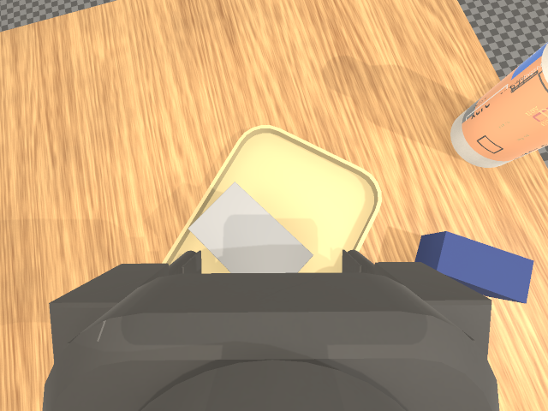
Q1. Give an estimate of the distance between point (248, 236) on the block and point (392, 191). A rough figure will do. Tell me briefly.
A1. 5 inches or so.

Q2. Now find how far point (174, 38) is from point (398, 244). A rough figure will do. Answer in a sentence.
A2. It's about 11 inches.

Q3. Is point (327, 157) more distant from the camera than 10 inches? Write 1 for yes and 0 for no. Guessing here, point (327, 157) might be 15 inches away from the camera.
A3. 0

